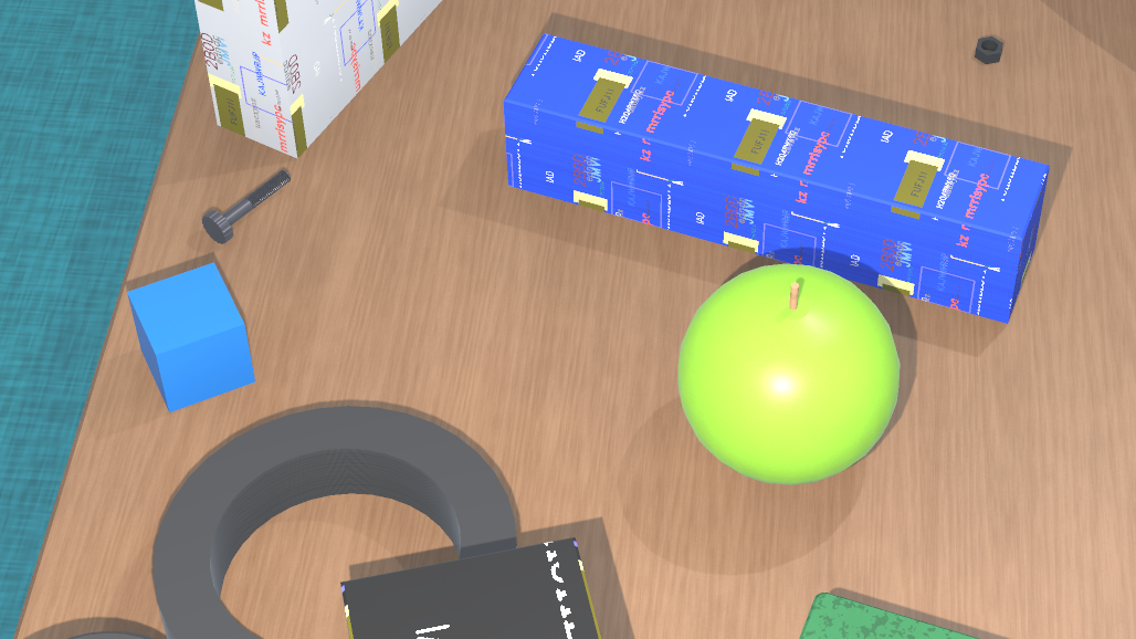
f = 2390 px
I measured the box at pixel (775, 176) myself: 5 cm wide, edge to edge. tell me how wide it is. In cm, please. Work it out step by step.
Real size = 5.0 cm (from the question)
No estimate is needed, so the answer is 5.0 cm.
